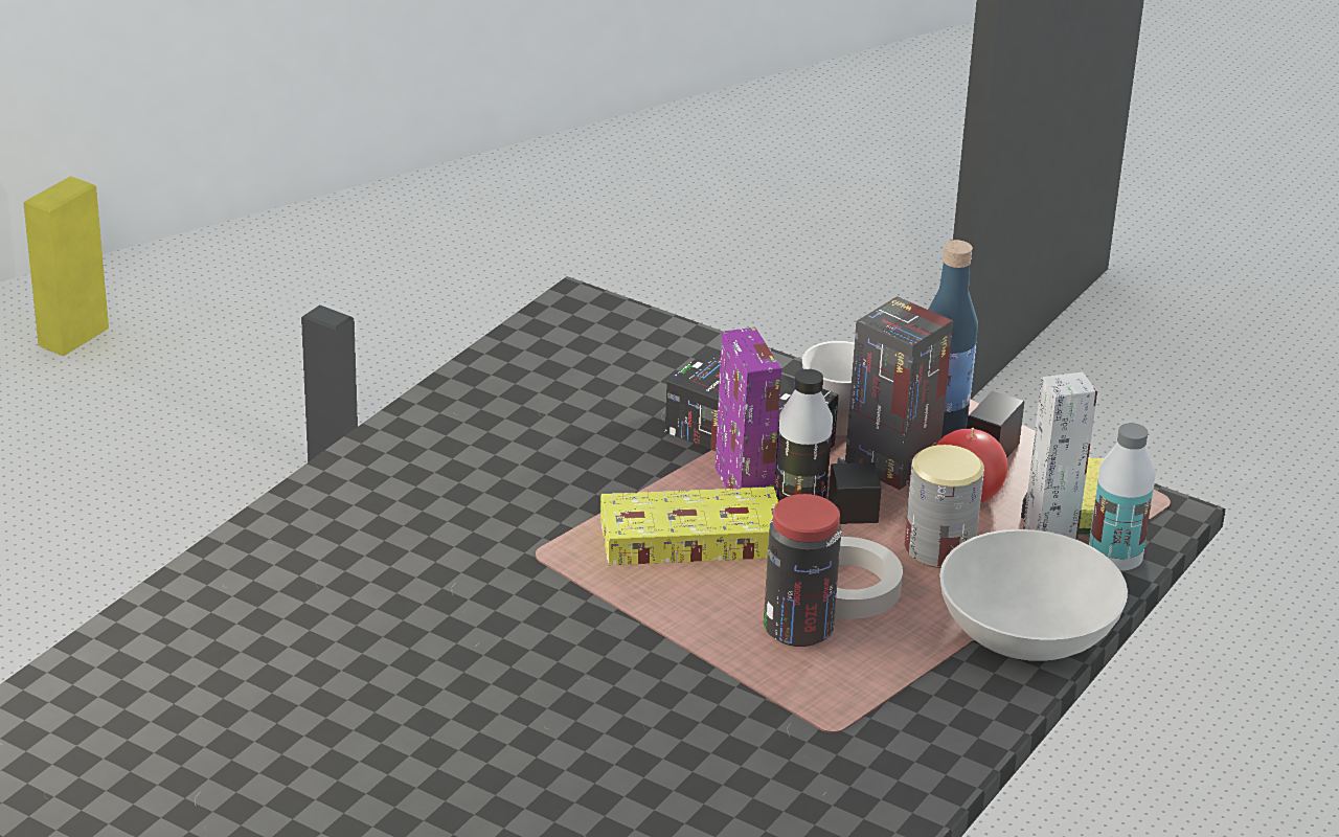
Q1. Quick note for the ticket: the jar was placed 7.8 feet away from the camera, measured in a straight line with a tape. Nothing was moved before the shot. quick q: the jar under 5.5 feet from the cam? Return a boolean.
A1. False

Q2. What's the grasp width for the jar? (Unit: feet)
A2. 0.2

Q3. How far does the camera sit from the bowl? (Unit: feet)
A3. 8.2

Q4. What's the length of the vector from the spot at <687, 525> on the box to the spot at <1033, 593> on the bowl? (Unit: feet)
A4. 1

